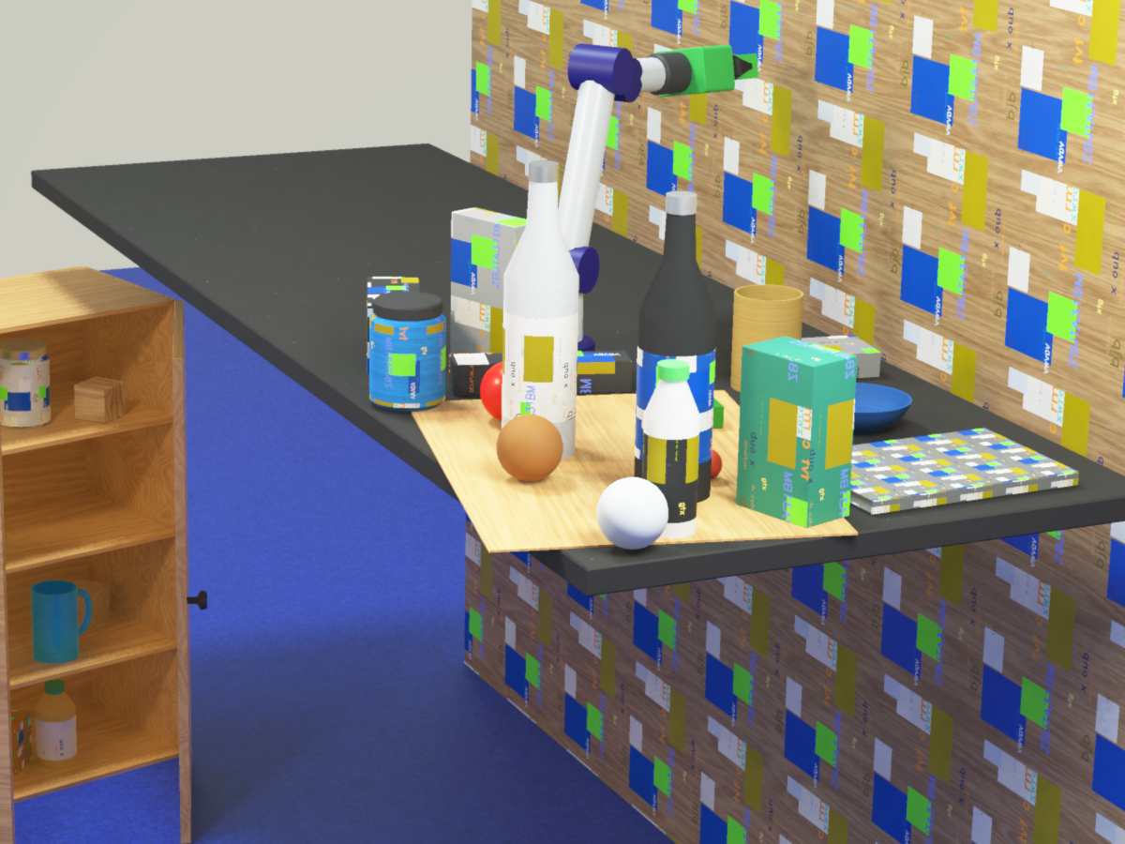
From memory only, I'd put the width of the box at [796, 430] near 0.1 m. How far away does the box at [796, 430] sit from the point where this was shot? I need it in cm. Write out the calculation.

Actual span: about 11.1 cm
Opposite edges: (739, 429), (852, 434)
Apparent span = sqrt((852 - 739)^2 + (434 - 429)^2) = 113 px
Focal length: about 2950 px
Distance from the camera = focal length * actual span / apparent span = 2950 * 11.1 / 113 = 289.8 cm
